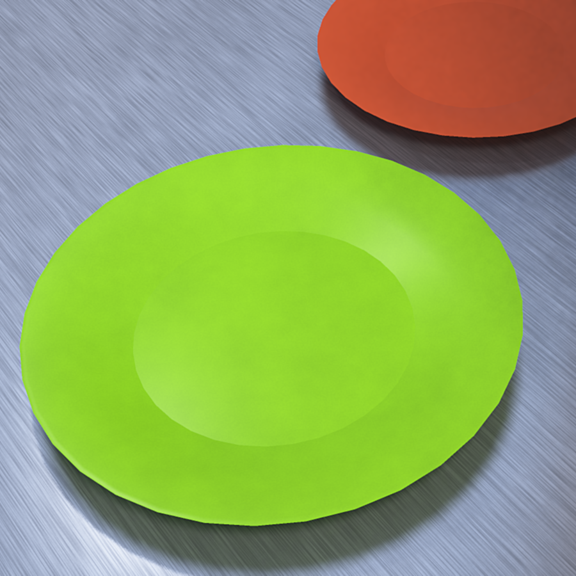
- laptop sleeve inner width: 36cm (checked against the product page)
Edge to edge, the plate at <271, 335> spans 25cm.
